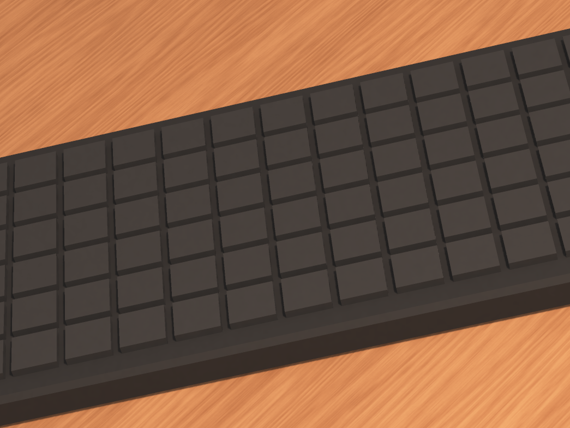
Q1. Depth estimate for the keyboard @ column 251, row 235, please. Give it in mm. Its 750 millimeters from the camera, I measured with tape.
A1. 750 millimeters.

